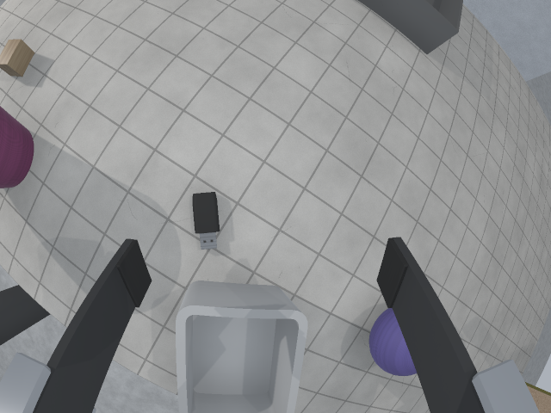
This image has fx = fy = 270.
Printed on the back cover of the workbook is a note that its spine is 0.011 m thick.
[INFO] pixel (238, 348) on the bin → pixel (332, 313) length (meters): 0.086
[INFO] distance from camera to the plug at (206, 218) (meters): 0.187
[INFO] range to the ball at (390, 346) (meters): 0.173
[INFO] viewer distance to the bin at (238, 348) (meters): 0.194
